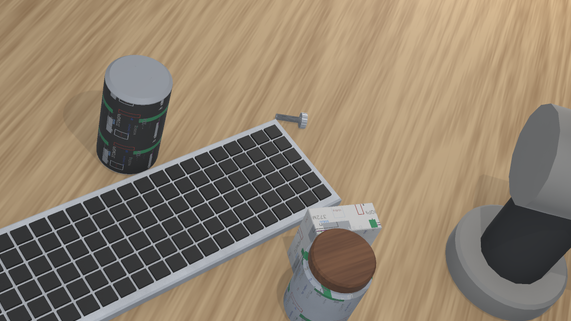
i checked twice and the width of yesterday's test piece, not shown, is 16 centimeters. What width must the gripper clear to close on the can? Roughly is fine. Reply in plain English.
6 centimeters wide.
